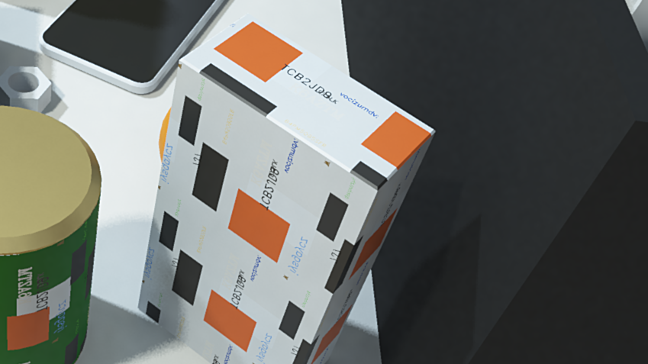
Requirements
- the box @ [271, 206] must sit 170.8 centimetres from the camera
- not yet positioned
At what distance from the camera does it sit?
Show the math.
True size ~ 9.4 cm
Endpoints: (161, 166), (372, 265)
Apparent size = sqrt((372 - 161)**2 + (265 - 166)**2) = 233 px
Focal length ~ 940 px
Distance = focal length * true size / apparent size = 940 * 9.4 / 233 = 37.9 cm
